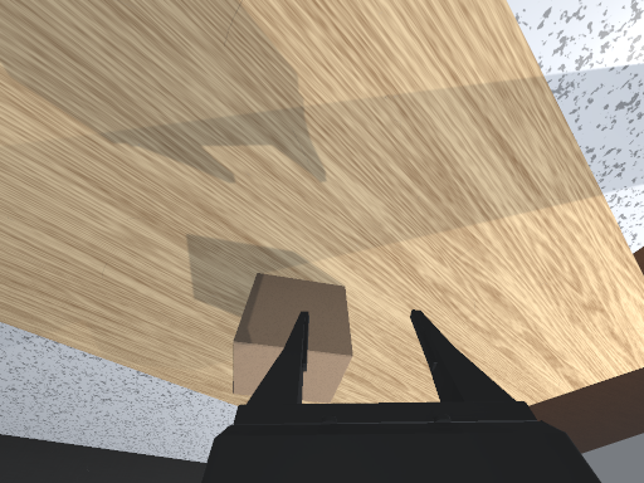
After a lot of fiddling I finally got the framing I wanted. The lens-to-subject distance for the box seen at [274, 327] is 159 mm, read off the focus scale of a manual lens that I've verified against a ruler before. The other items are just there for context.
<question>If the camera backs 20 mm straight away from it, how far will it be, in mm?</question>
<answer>179</answer>
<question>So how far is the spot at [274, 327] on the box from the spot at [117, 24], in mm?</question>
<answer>181</answer>
